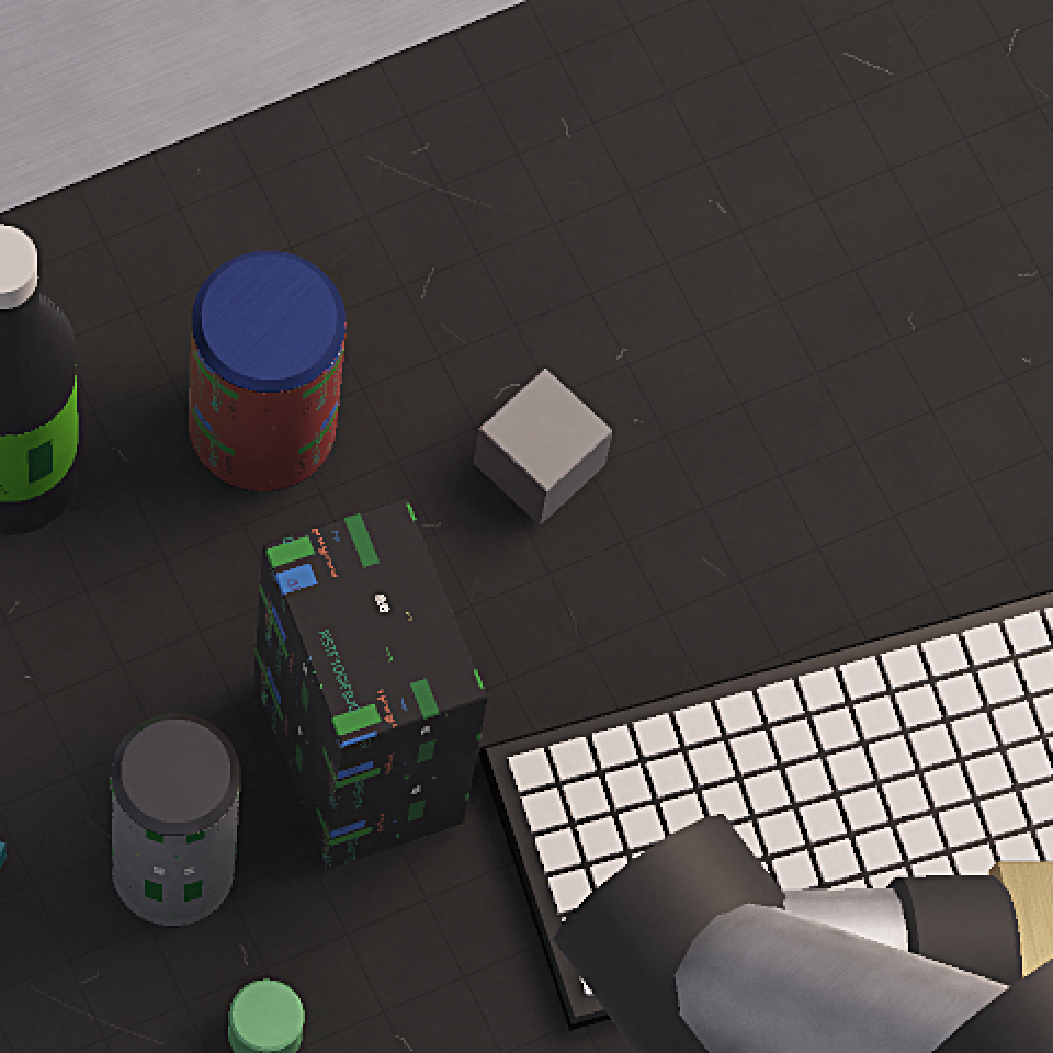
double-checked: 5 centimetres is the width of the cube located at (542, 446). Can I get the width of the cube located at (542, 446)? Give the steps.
Physical size = 5.0 cm (as stated)
Answer: 5.0 cm
